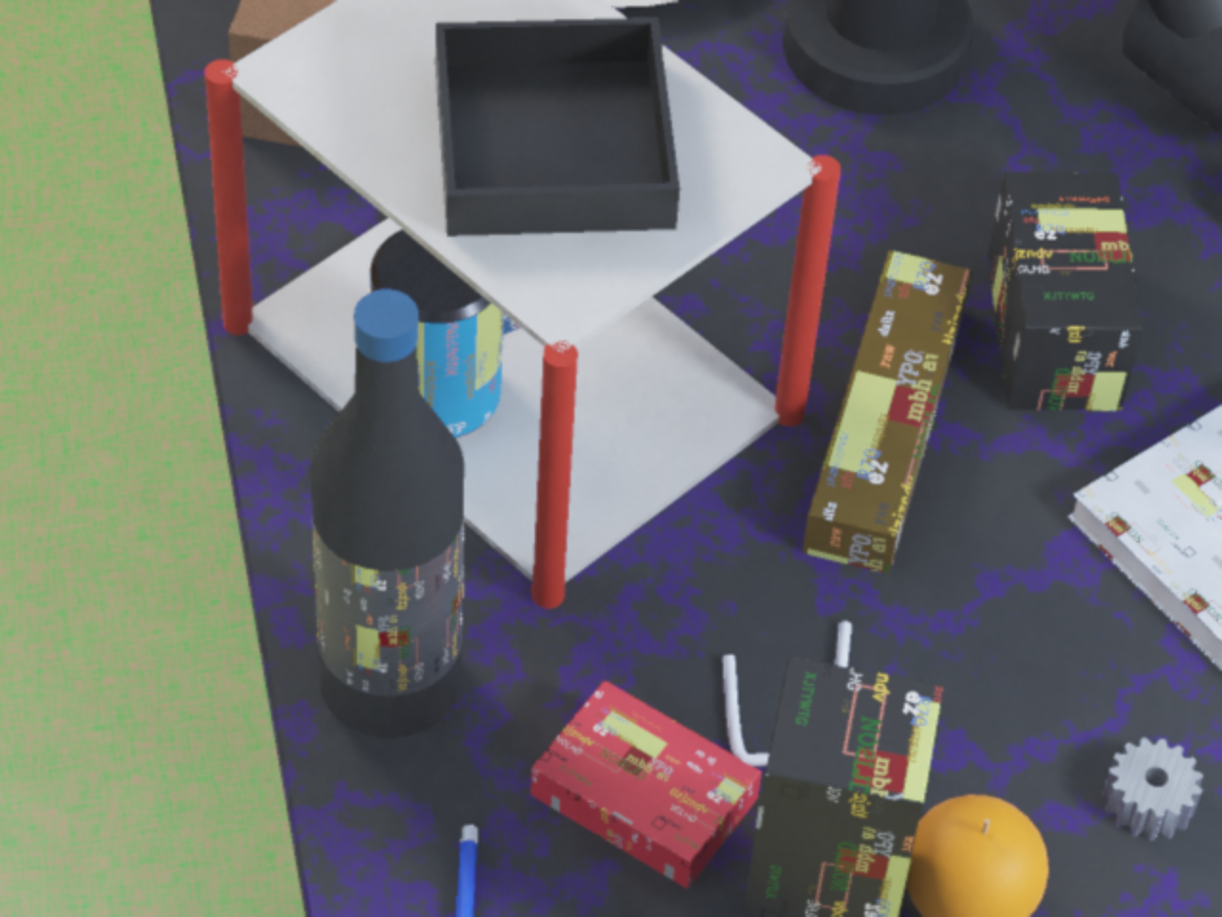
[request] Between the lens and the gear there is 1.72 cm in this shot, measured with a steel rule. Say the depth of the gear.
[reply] That 1.72 cm doesn't fit this picture. I'd estimate 1.72 metres.
